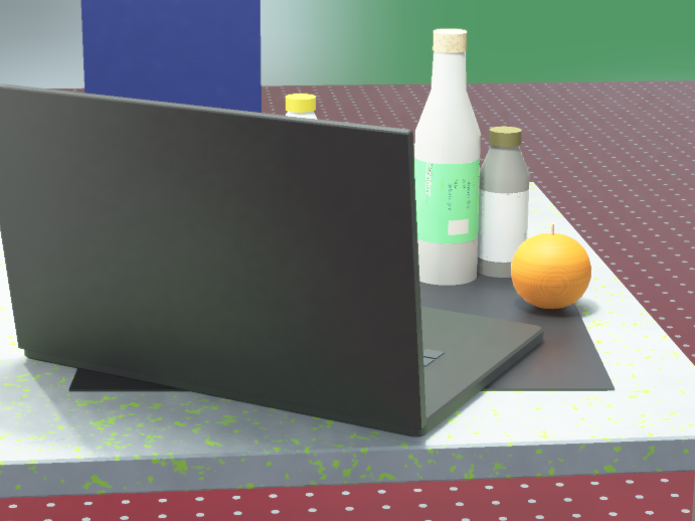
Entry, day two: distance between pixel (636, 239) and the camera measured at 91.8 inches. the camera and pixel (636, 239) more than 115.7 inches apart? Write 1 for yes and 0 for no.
0
